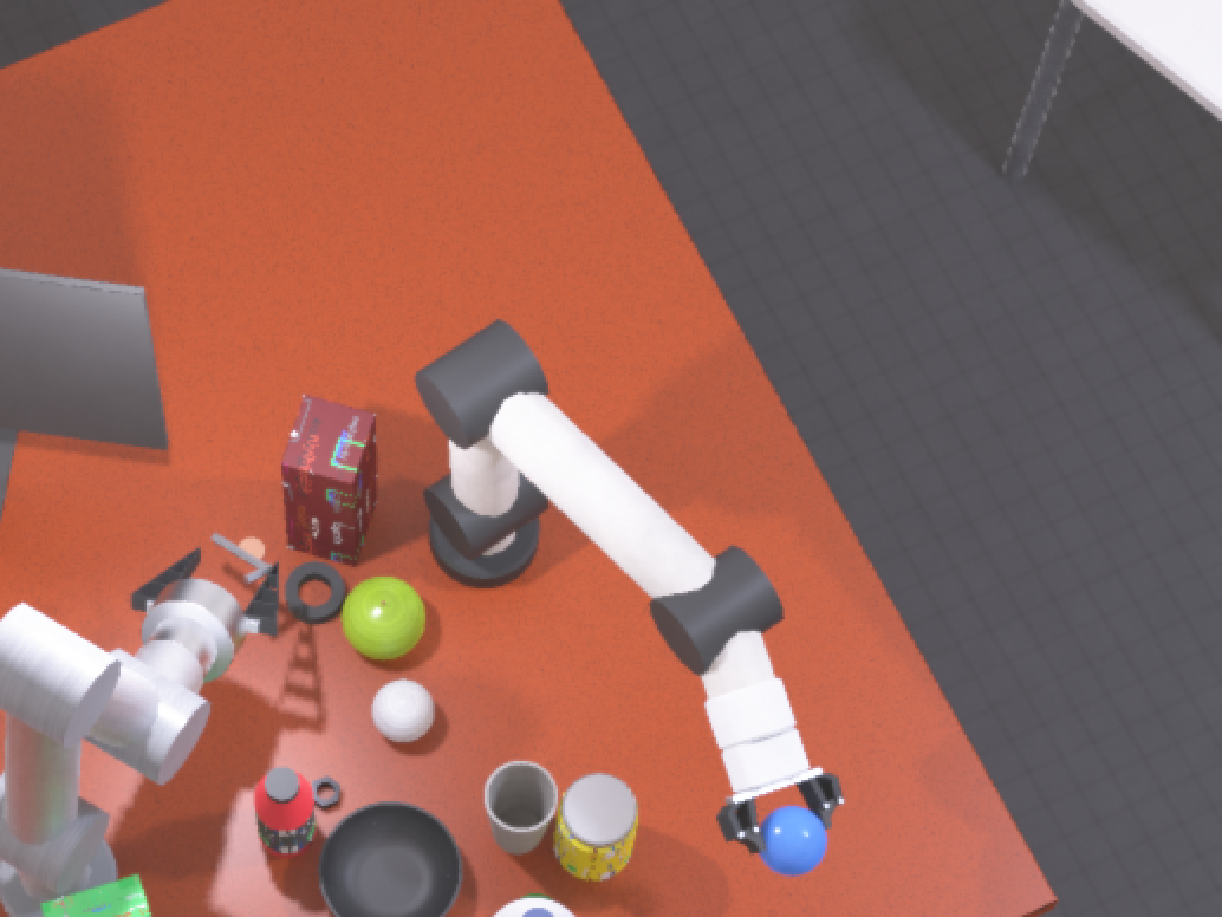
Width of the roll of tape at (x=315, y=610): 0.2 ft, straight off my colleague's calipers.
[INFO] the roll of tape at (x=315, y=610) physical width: 0.2 ft
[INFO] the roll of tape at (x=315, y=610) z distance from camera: 11.9 ft
